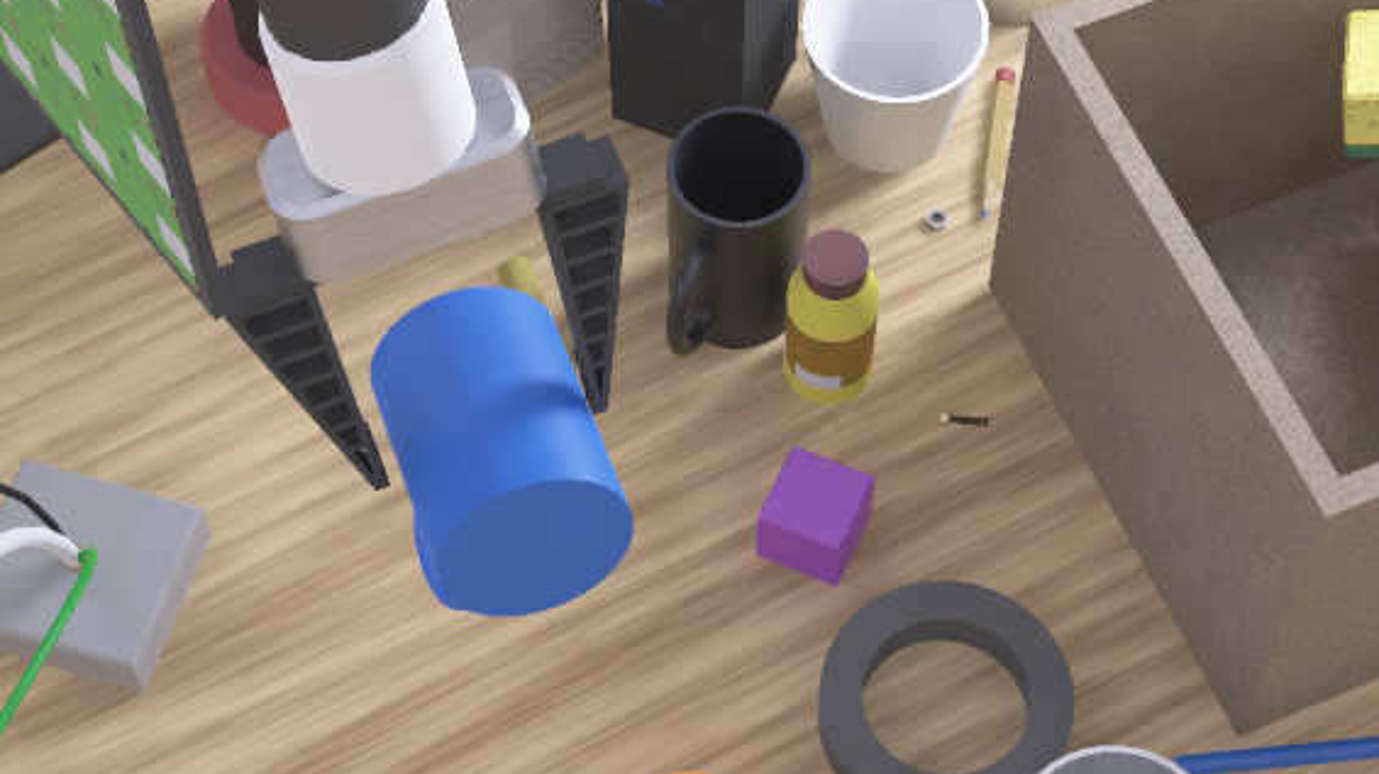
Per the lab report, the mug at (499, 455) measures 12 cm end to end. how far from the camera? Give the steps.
Physical size = 12.0 cm (your figure)
Opposite edges: (444, 294), (548, 607)
Apparent size = √((548 − 444)² + (607 − 294)²) = 330 px
Focal length ≈ 3000 px
Depth = focal length × physical size ÷ apparent size = 3000 × 12.0 ÷ 330 = 109.1 cm
